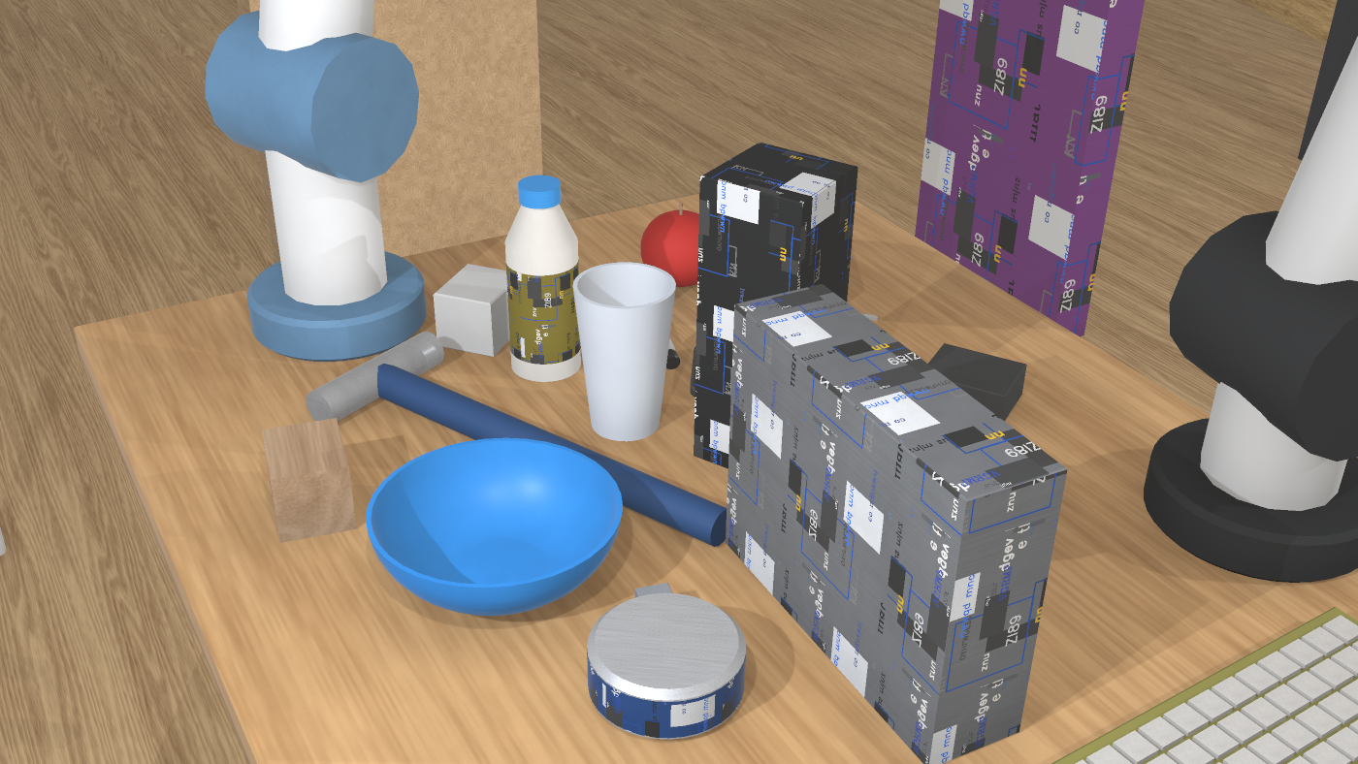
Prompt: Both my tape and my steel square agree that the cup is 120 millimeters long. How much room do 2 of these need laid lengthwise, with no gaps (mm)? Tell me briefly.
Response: That comes to 240 millimeters.

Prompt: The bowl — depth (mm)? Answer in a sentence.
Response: The range from the camera to the bowl is 876 millimeters.

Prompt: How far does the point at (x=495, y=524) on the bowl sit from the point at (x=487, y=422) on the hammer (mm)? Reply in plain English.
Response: Straight-line distance, the point at (x=487, y=422) on the hammer to the point at (x=495, y=524) on the bowl: 93 millimeters.

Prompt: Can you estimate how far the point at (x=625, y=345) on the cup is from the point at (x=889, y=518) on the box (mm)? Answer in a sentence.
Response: From the point at (x=889, y=518) on the box to the point at (x=625, y=345) on the cup it is 282 millimeters.

